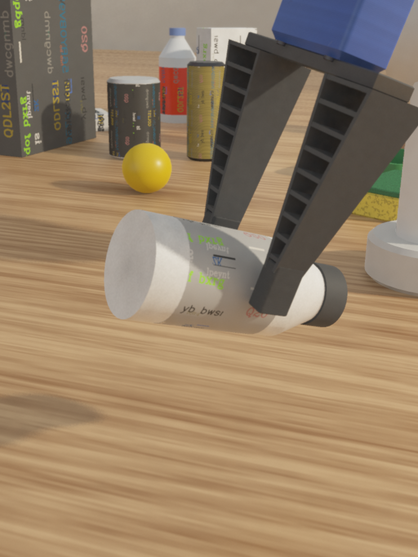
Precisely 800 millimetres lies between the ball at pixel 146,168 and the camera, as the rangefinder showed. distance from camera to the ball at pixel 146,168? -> It's 800 millimetres away.
